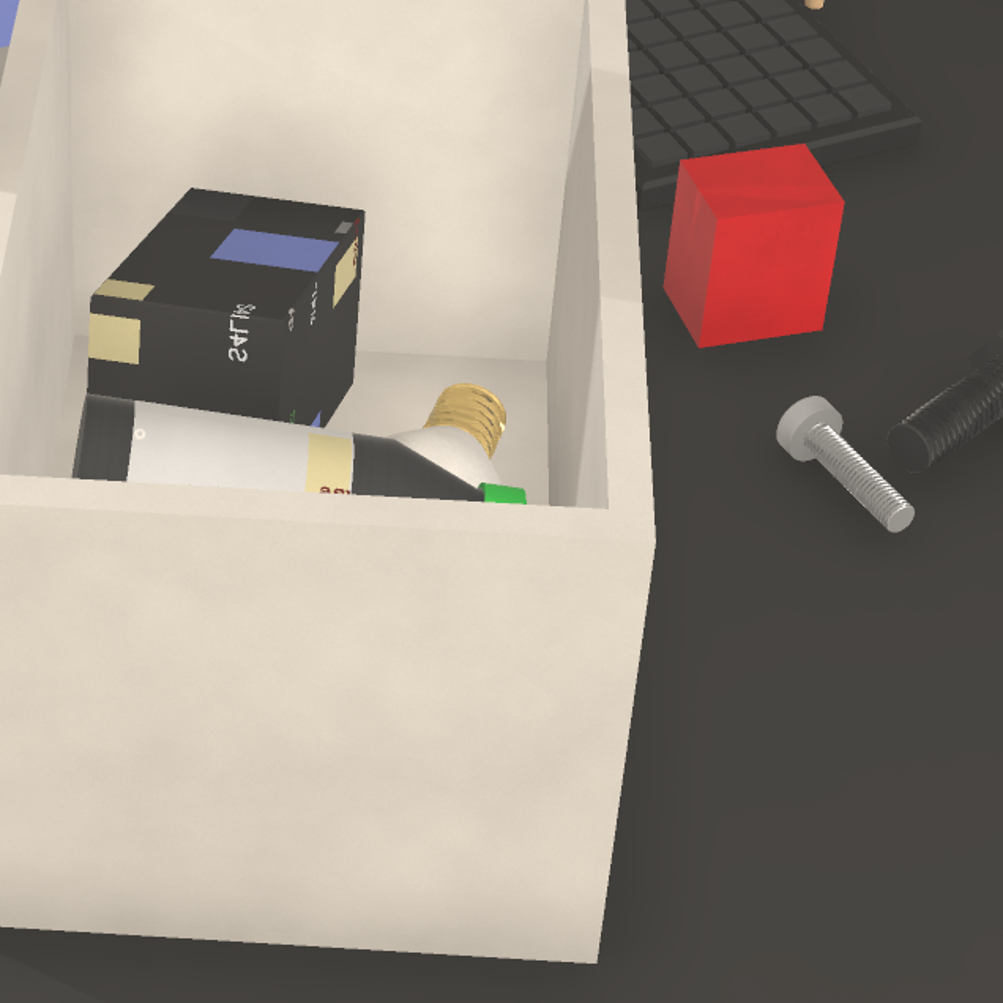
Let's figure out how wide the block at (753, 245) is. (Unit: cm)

~6.6 cm

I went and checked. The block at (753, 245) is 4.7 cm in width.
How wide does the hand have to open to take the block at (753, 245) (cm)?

4.7 cm

